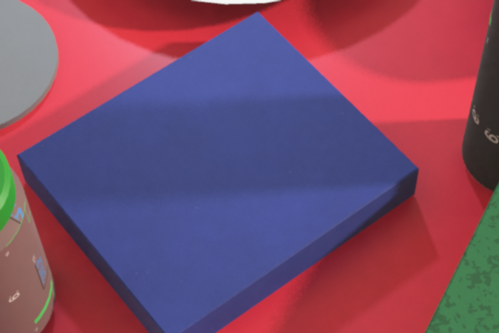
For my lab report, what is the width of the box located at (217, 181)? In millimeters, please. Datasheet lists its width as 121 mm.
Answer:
121 mm wide.
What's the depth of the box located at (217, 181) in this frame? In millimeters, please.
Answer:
That's 465 mm.
